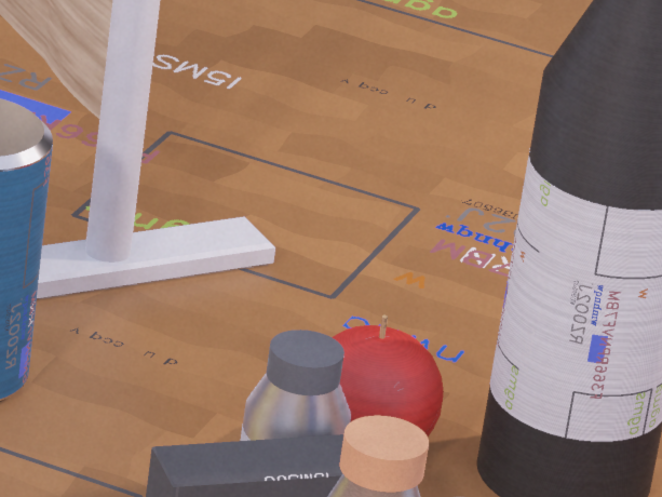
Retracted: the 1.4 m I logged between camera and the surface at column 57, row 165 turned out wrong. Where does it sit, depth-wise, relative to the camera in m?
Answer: 1.9 m
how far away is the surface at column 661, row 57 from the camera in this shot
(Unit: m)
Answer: 1.6 m
